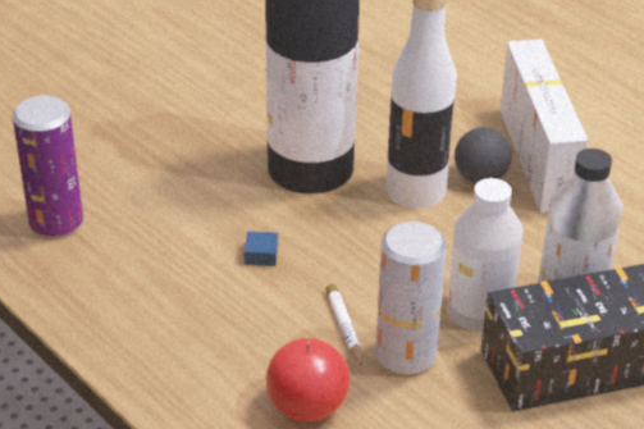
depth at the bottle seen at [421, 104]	1.346 m
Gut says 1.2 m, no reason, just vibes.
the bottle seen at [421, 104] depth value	1.346 m
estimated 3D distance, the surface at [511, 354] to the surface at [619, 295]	0.11 m
